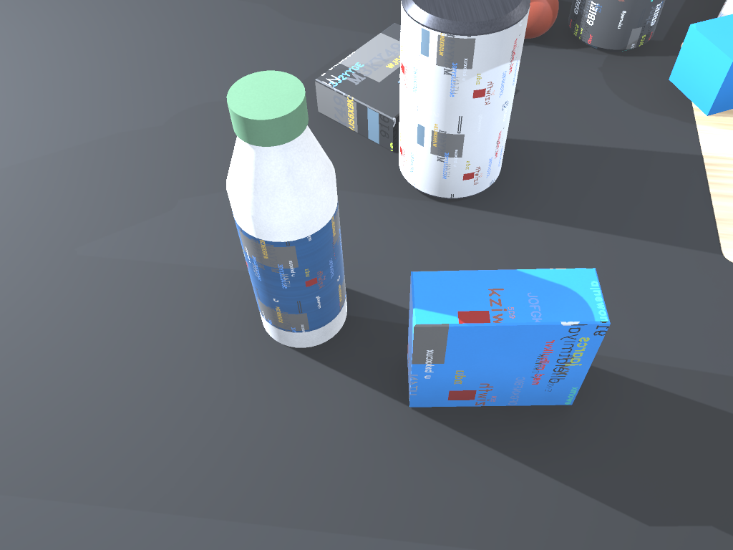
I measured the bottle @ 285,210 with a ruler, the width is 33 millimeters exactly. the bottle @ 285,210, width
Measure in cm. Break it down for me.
Physical size ≈ 3.3 cm (your figure)
No estimate is needed, so the answer is 3.3 cm.
